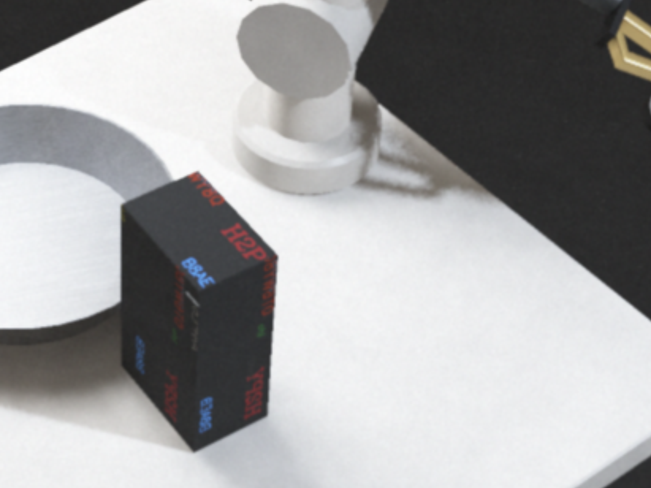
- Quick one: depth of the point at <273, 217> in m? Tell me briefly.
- About 1.73 meters from the camera.
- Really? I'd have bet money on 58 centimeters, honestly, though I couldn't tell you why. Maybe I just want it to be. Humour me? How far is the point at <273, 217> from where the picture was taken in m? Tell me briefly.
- Looks like 1.73 meters.
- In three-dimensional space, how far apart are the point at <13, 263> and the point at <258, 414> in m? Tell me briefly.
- 0.23 meters
